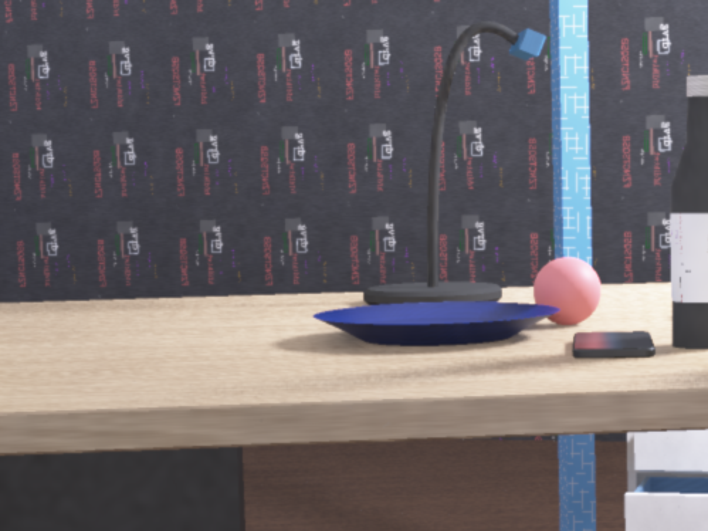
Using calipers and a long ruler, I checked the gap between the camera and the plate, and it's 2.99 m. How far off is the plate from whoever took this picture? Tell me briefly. I'll go with the given 2.99 m.
